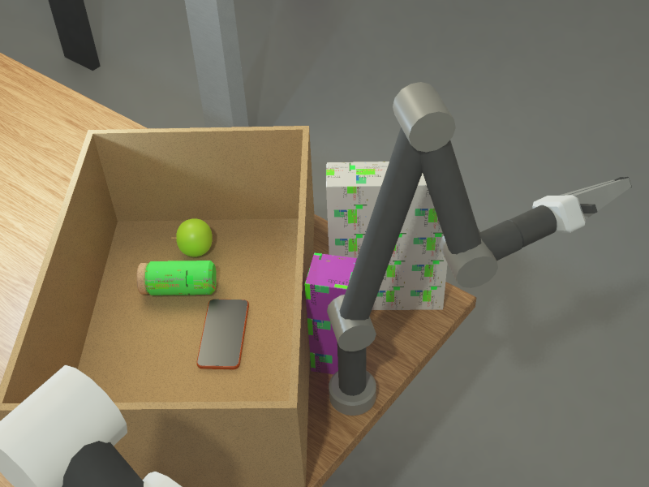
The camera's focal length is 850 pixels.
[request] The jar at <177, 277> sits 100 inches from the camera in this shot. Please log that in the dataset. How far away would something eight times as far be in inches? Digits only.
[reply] 800
